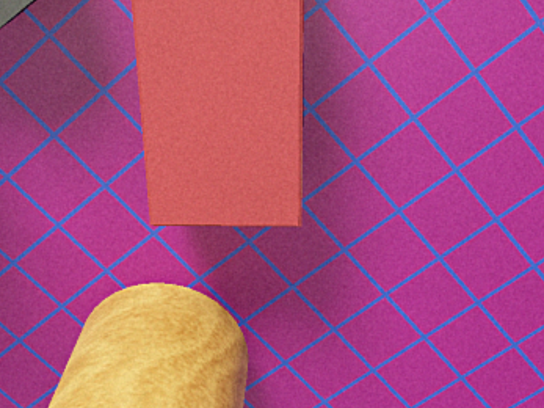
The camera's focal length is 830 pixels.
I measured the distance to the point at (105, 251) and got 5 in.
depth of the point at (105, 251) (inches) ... 5
